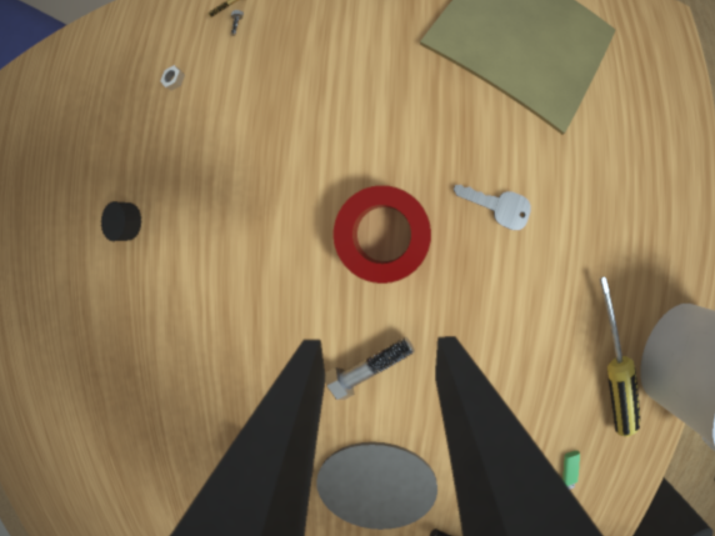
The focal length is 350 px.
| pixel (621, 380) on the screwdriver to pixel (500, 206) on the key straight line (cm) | 14.2 |
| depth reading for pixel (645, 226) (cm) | 17.9 |
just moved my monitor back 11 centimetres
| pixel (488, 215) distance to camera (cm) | 19.6 |
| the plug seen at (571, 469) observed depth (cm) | 19.5 |
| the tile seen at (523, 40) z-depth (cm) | 17.5 |
